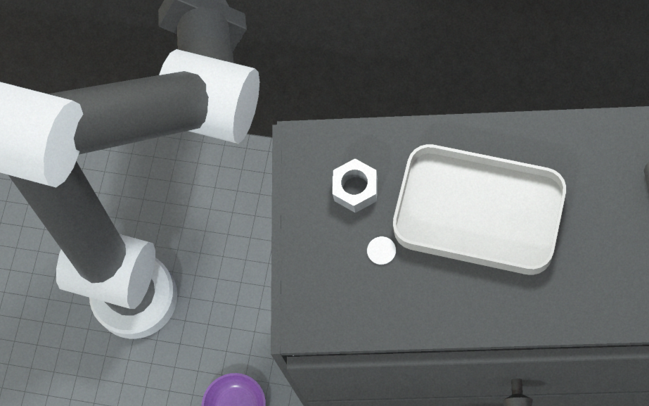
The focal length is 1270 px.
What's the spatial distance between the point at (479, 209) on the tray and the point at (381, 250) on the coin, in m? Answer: 0.096
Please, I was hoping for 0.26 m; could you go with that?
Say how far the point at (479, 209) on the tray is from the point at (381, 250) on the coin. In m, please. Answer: 0.096
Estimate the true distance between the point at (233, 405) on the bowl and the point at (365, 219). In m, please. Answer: 0.548
